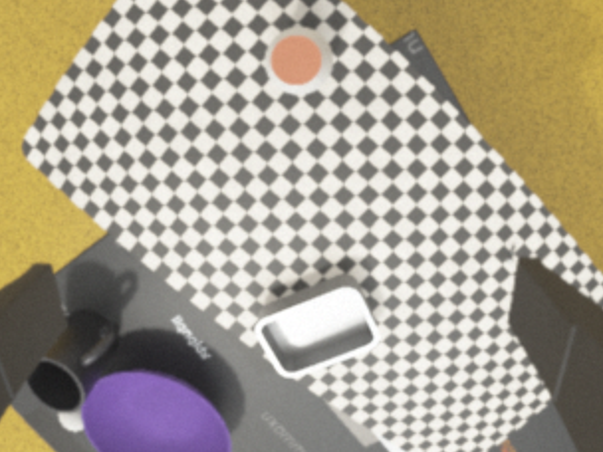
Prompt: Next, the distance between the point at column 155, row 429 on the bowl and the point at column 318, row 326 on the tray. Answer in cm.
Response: 24.9

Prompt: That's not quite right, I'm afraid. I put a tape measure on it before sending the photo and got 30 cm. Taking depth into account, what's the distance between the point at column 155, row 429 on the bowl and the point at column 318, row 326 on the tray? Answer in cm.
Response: 30

